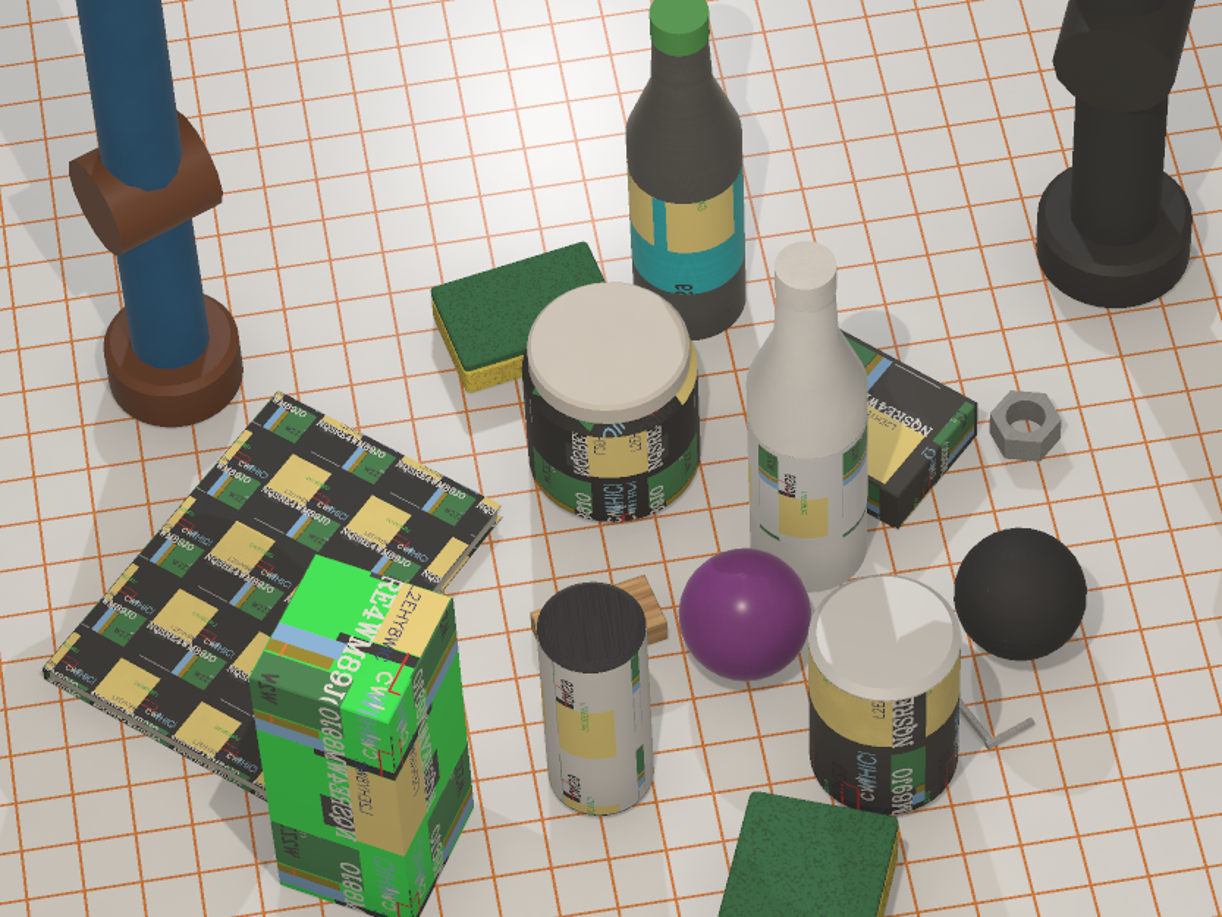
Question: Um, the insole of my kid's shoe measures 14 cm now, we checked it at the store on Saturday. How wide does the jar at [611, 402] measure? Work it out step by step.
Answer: Depth ≈ 277.7 cm
Endpoints: (525, 405), (698, 398)
Apparent span = √((698 − 525)² + (405 − 398)²) = 173 px
Focal length ≈ 5460 px
True span = depth × apparent span ÷ focal length = 277.7 × 173 ÷ 5460 = 8.8 cm
